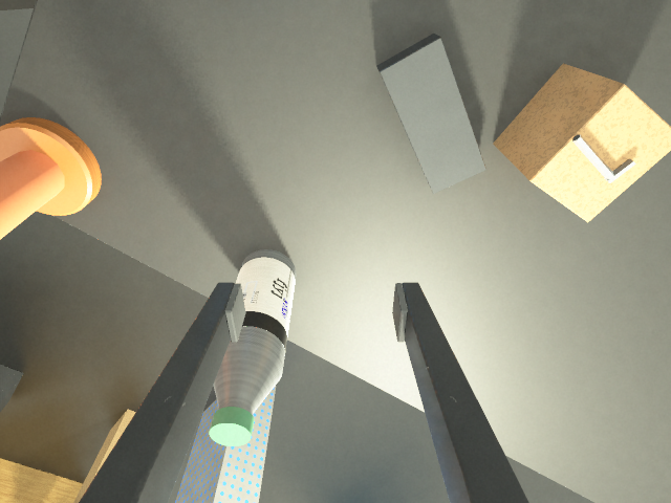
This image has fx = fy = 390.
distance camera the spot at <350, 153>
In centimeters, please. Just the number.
36.6

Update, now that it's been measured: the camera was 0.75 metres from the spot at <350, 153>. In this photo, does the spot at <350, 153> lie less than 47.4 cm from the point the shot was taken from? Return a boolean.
False

